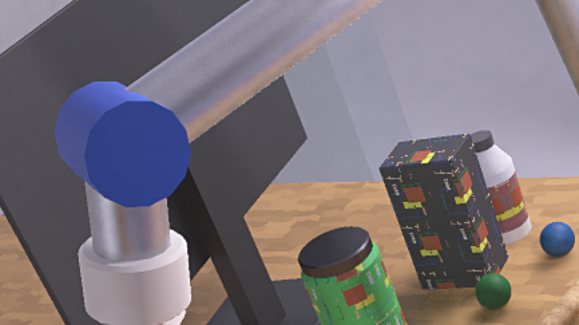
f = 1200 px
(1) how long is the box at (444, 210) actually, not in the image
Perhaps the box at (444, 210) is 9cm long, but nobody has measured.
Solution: approx. 17cm
